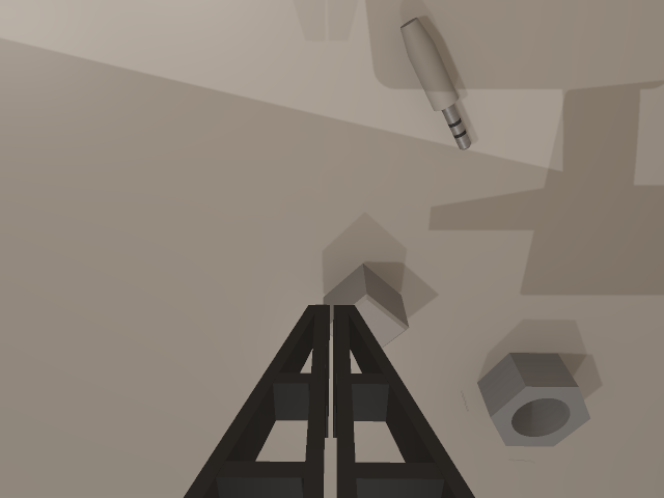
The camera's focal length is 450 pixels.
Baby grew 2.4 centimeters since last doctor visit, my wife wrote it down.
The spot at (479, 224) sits 14.4 centimeters from the camera.
